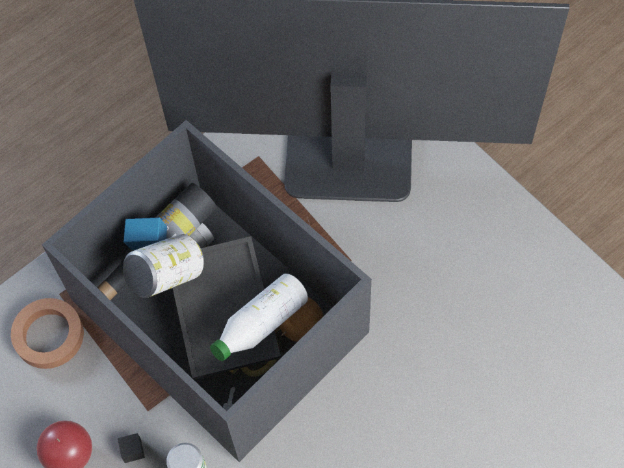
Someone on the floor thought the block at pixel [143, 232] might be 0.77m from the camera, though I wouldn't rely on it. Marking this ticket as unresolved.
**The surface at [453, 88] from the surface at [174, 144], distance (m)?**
0.45m

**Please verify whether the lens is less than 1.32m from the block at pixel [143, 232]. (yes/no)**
no

